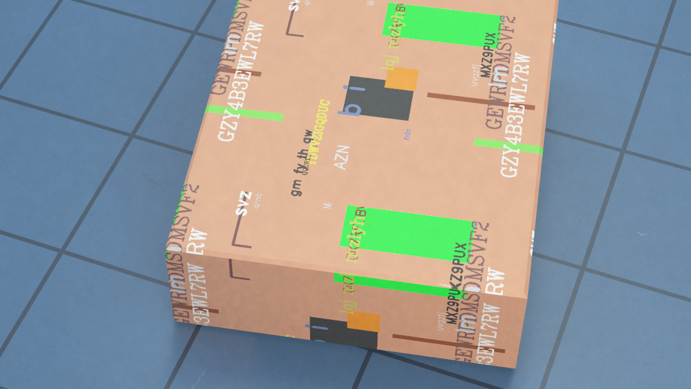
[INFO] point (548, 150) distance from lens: 37 centimetres
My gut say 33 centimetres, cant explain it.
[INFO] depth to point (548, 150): 37 centimetres
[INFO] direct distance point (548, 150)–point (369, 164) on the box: 6 centimetres
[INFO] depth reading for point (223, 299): 33 centimetres
